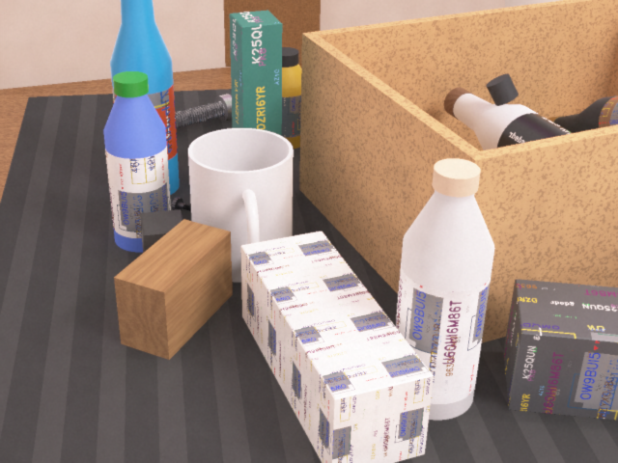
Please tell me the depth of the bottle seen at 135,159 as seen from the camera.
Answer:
Around 80.7 centimetres.
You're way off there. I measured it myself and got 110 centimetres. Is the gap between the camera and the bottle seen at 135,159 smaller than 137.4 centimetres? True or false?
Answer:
True.
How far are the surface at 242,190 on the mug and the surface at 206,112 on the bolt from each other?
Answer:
Around 47.4 centimetres.
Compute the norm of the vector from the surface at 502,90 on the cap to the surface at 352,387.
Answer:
Around 53.7 centimetres.
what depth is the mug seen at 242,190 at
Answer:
Around 104.8 centimetres.
